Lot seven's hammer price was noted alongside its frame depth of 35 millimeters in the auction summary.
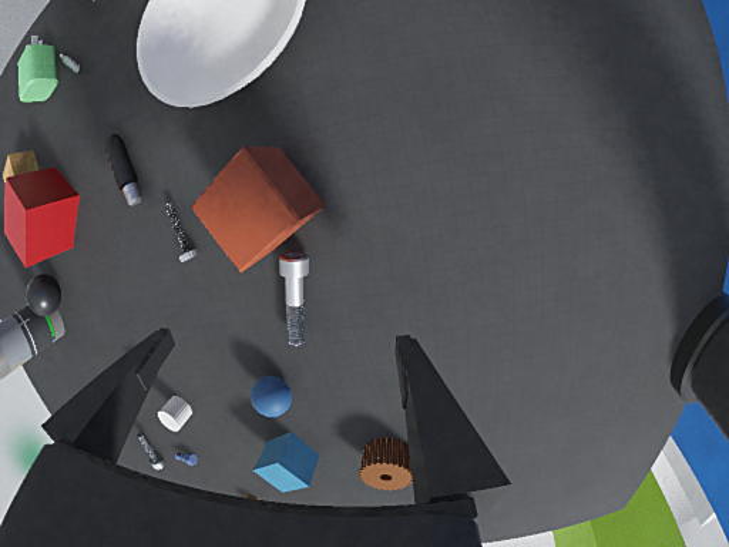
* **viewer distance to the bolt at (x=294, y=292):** 160 millimeters.
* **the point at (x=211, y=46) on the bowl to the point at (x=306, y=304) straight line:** 157 millimeters.
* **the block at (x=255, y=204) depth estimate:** 119 millimeters.
